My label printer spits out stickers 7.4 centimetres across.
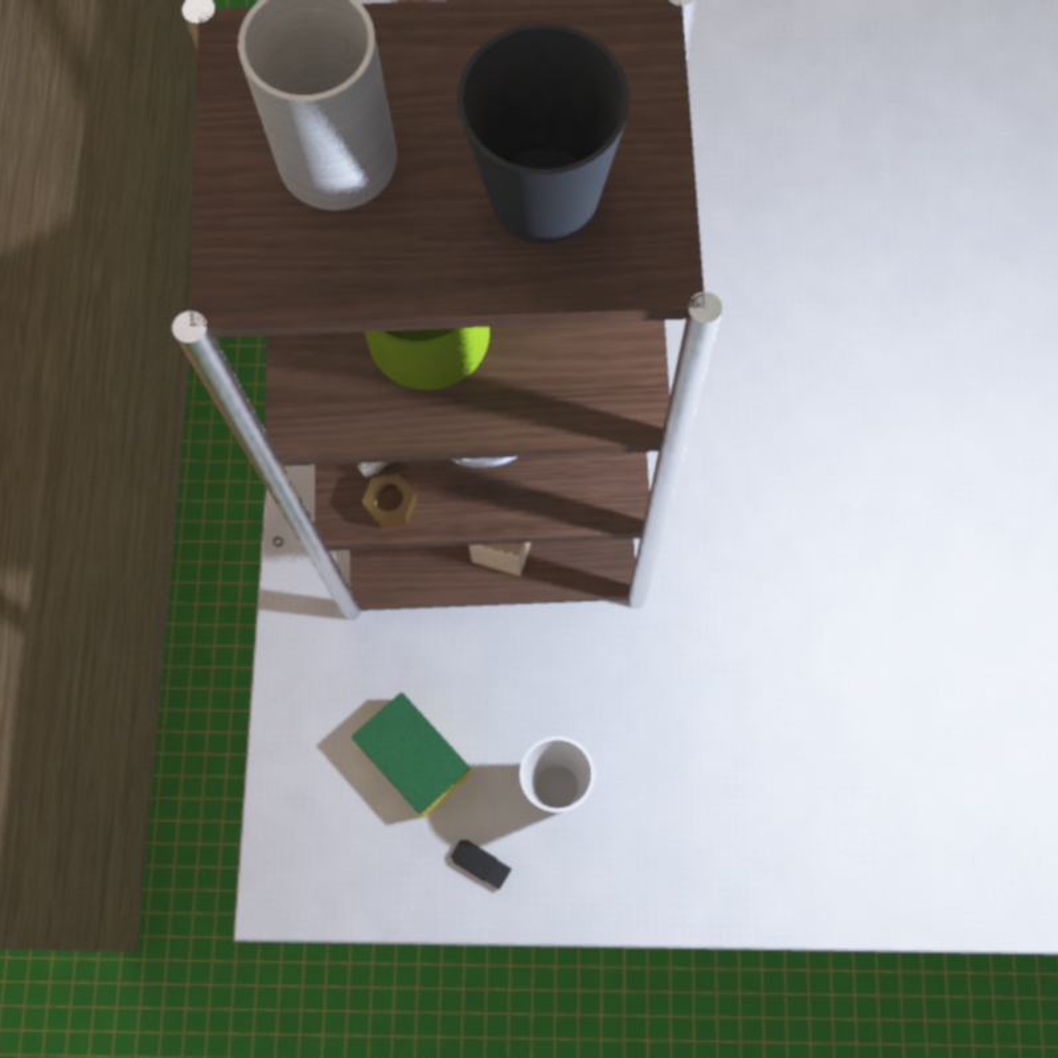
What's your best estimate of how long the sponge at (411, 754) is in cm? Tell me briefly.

The true length of the sponge at (411, 754), not its pixel size, is 10.2 centimetres.

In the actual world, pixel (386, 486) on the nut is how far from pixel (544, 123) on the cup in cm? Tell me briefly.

The distance from pixel (386, 486) on the nut to pixel (544, 123) on the cup is 48.4 centimetres.

